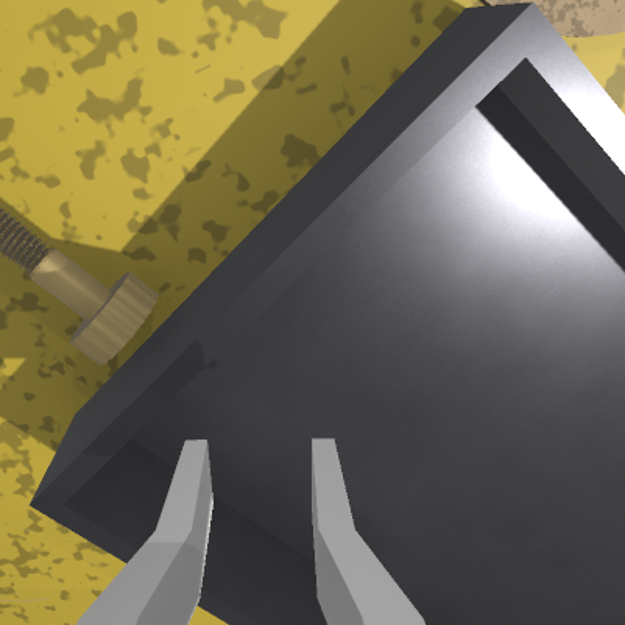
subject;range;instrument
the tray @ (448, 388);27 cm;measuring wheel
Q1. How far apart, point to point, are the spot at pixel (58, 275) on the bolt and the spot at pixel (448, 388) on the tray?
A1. 17.8 cm

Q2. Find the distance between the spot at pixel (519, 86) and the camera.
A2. 18.5 cm

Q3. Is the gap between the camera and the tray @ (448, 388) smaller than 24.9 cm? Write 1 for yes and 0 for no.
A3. 0

